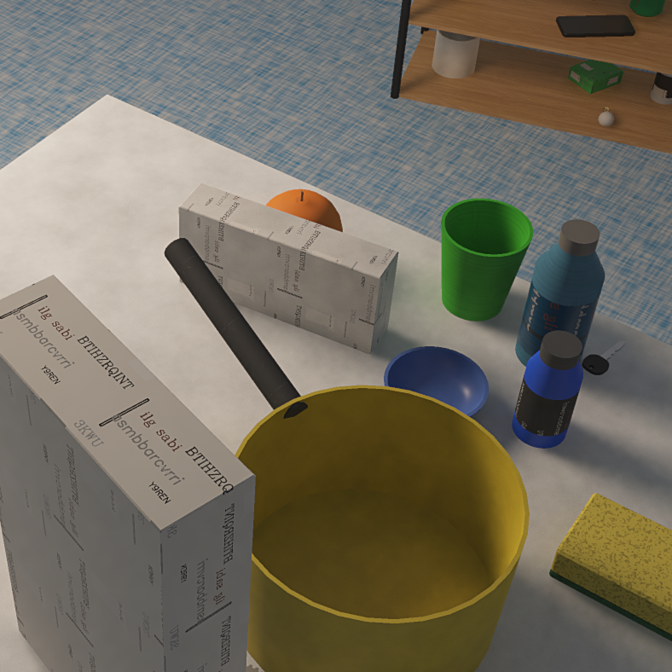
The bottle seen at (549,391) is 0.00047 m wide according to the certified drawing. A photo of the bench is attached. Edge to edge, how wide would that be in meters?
It looks closer to 0.043 m, so I'd double-check that 0.00047 m.
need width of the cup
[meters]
0.07 m.
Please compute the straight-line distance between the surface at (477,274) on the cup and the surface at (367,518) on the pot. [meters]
0.246 m.
